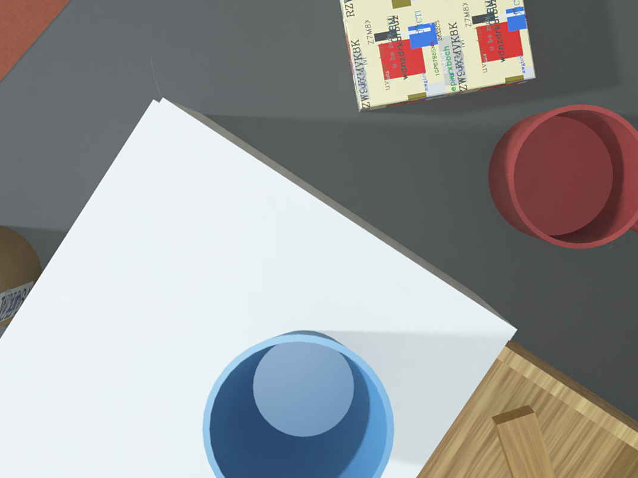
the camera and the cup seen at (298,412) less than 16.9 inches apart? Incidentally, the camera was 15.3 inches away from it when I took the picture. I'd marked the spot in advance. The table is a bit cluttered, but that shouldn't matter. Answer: yes
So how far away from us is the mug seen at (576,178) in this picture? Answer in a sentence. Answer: The camera is separated from the mug seen at (576,178) by 19.6 inches.
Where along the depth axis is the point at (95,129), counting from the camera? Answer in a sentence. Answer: The range from the camera to the point at (95,129) is 19.7 inches.
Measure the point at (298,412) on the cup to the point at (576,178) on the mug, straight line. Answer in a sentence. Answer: The point at (298,412) on the cup and the point at (576,178) on the mug are 7.7 inches apart.
